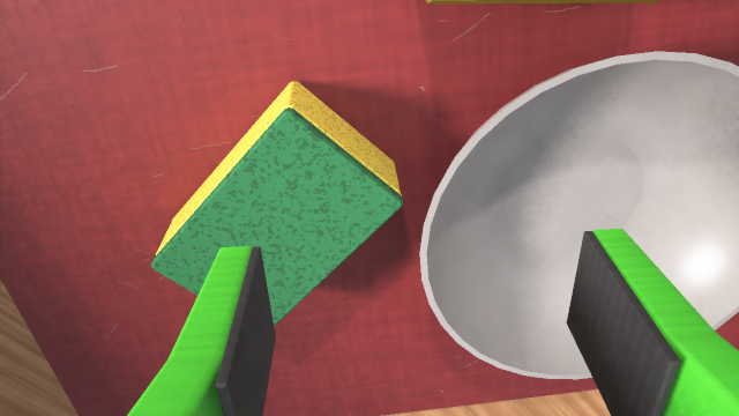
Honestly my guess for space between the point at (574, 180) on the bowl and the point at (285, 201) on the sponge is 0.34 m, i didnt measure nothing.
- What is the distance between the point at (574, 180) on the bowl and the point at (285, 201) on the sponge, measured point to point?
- As the crow flies, the point at (574, 180) on the bowl to the point at (285, 201) on the sponge is 0.14 m.
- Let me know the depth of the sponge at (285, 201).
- The z-distance from the camera to the sponge at (285, 201) is 0.23 m.
